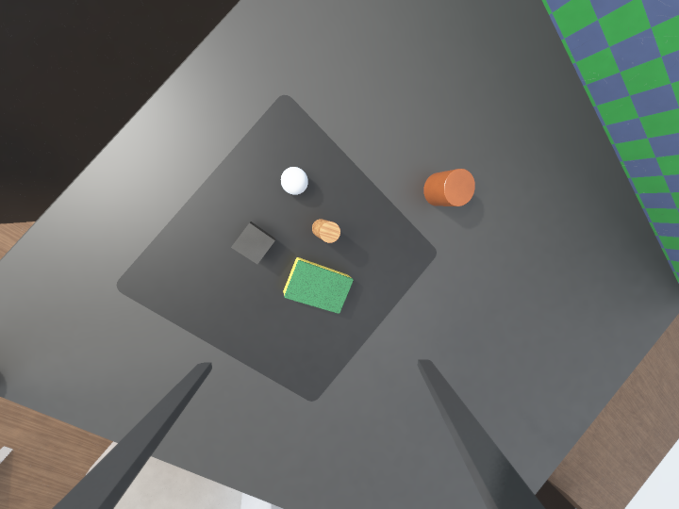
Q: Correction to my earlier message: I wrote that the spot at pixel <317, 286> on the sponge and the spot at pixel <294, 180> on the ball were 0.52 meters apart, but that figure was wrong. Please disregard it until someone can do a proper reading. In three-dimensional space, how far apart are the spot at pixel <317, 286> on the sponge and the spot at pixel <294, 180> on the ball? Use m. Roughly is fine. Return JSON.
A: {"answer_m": 0.17}
